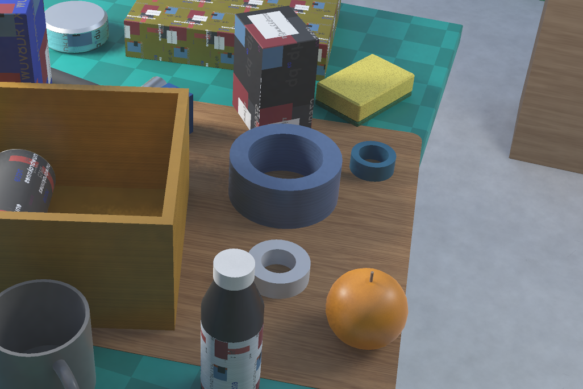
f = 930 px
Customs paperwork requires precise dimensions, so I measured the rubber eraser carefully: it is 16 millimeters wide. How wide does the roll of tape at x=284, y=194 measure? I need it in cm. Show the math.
Depth: about 91.1 cm
Opposite edges: (229, 172), (340, 179)
Span in the image = sqrt((340 - 229)^2 + (179 - 172)^2) = 111 px
Actual span = depth * span in the image / focal length = 91.1 * 111 / 930 = 10.9 cm
